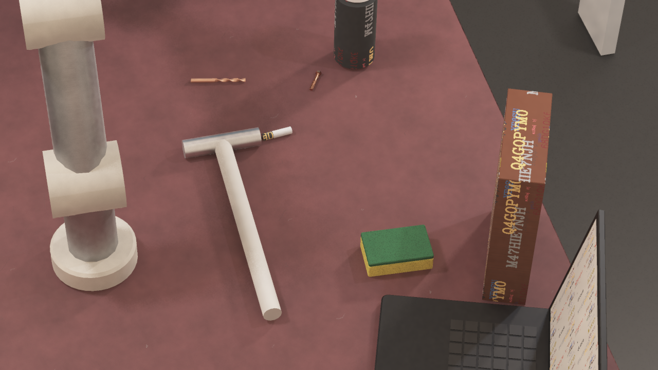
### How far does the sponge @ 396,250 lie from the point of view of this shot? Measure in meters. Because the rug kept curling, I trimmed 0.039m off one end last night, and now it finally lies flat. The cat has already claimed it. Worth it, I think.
2.24m

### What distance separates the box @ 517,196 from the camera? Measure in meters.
2.07m

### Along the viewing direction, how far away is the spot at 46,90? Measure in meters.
2.06m

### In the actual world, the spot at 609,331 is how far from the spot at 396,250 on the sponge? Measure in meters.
1.25m

